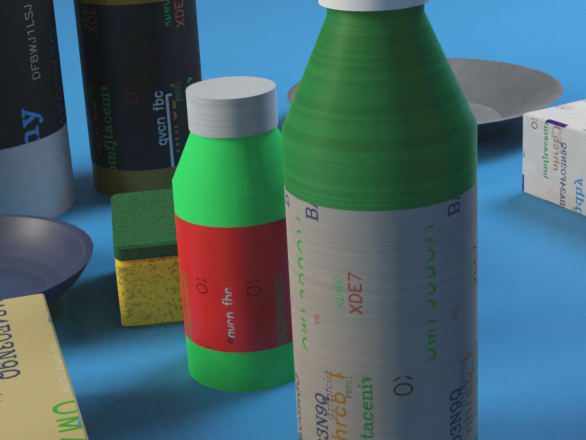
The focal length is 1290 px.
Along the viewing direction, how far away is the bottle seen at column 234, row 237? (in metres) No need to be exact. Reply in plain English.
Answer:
The camera depth at the bottle seen at column 234, row 237 is 0.42 m.
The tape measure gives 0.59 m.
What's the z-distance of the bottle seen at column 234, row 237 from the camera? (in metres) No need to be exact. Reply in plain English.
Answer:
The camera is separated from the bottle seen at column 234, row 237 by 0.59 m.
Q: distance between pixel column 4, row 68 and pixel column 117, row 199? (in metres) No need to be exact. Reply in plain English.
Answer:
The 3D distance between pixel column 4, row 68 and pixel column 117, row 199 comes to 0.13 m.
